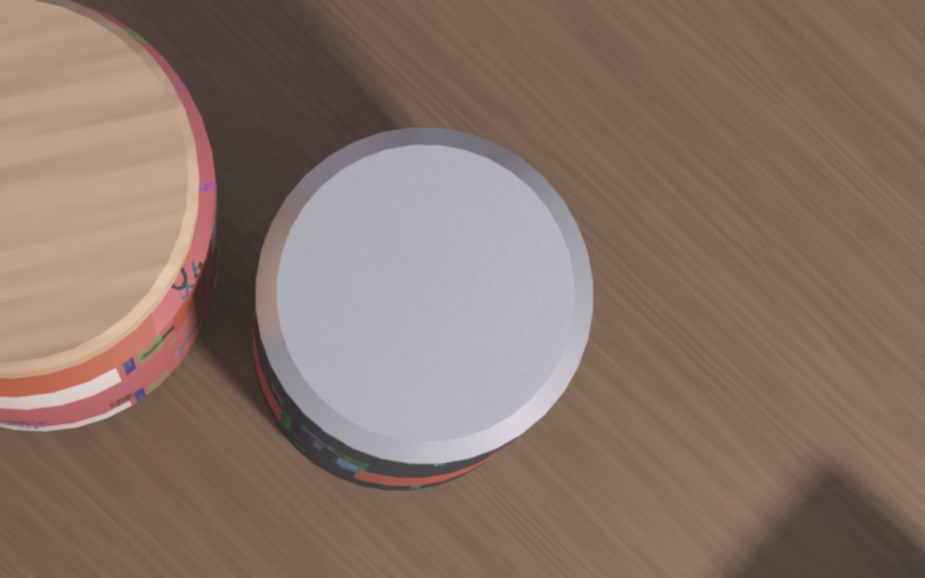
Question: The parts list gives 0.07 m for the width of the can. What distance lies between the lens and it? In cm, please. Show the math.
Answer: Physical span = 7.0 cm, as given
Endpoints: (254, 309), (592, 309)
Span in the image = 592 - 254 = 338 px
Focal length ≈ 3510 px
Distance = focal length × physical span / span in the image = 3510 × 7.0 / 338 = 72.7 cm
